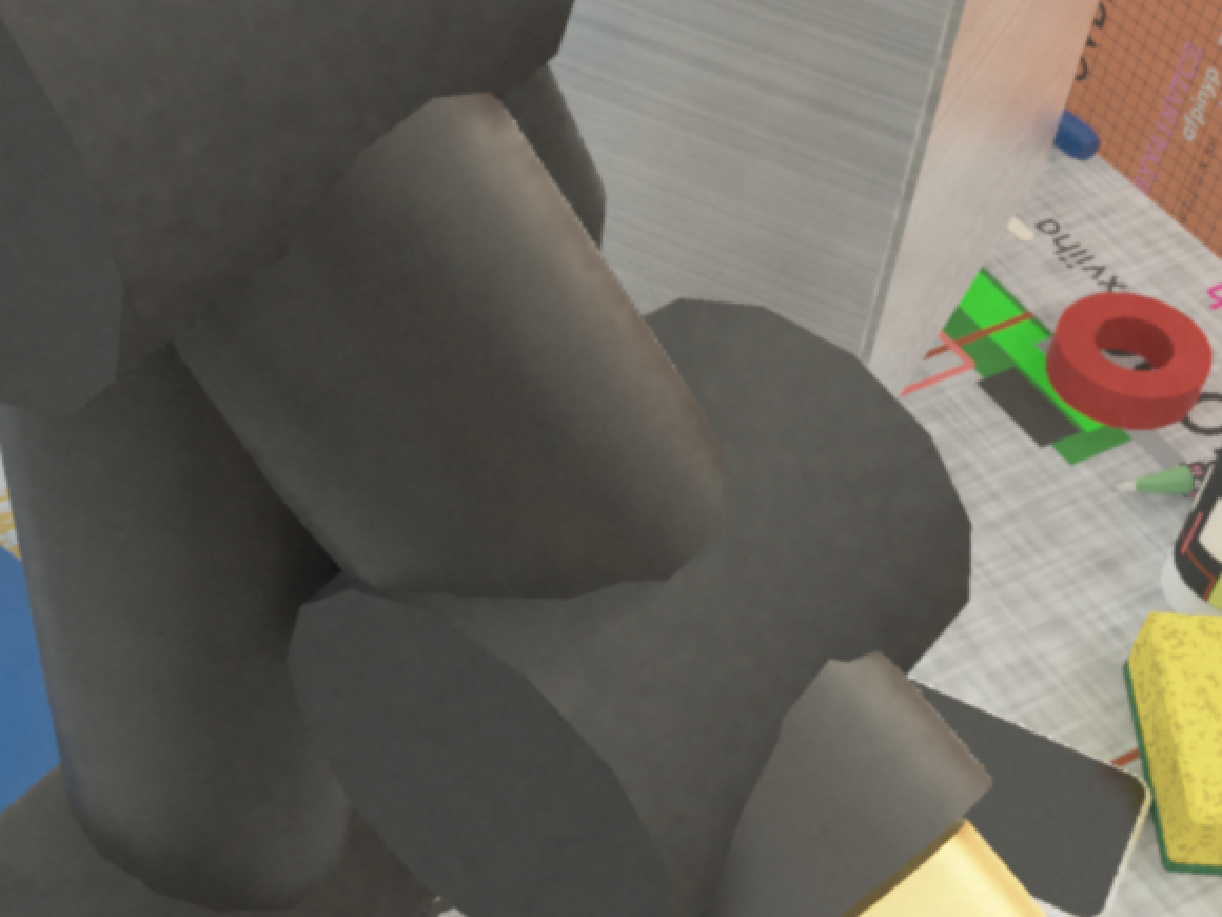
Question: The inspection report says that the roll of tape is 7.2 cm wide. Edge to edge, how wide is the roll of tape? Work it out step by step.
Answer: Actual size = 7.2 cm (as stated)
No estimate is needed, so the answer is 7.2 cm.
